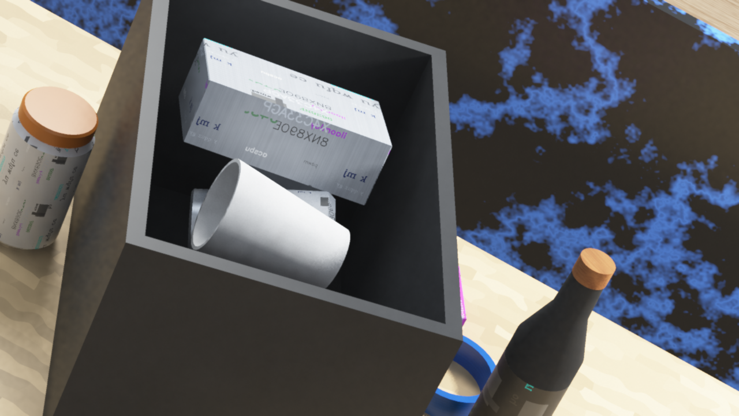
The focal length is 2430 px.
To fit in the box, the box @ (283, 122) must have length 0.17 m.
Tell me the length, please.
0.18 m.

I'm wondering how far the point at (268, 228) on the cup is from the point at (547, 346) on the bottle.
0.25 m.

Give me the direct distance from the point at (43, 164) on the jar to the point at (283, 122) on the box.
0.2 m.

